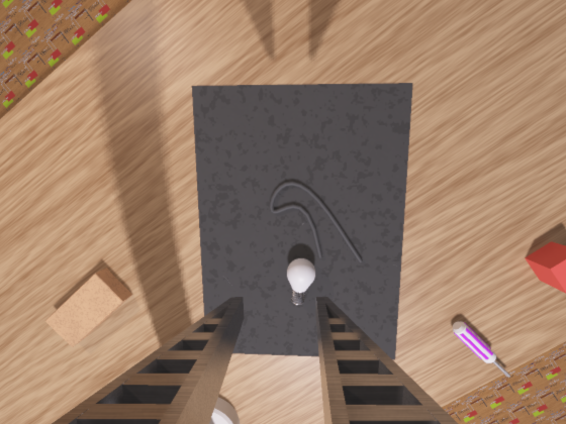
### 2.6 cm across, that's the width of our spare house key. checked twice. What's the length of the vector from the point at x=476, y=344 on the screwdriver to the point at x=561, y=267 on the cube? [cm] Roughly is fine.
13

